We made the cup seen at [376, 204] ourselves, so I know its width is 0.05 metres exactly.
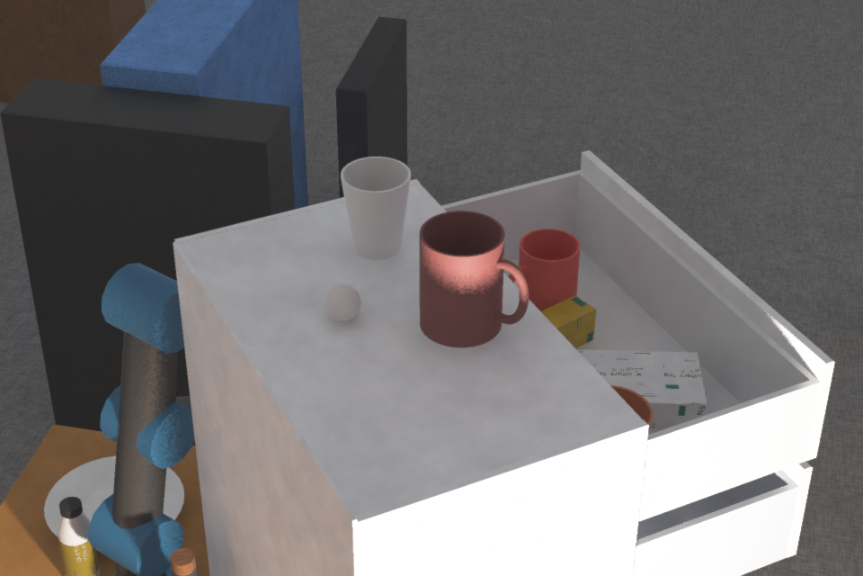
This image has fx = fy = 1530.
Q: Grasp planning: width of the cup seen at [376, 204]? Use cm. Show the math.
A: True span = 5.0 cm (your figure)
So the width is 5.0 cm.
